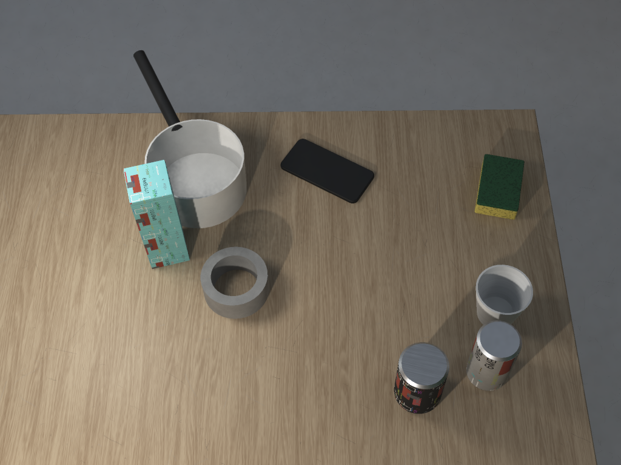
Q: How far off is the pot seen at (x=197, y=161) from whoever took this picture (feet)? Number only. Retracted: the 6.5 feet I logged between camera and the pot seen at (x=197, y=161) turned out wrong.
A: 5.3
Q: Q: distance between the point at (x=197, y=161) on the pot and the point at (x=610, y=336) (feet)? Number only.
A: 3.7
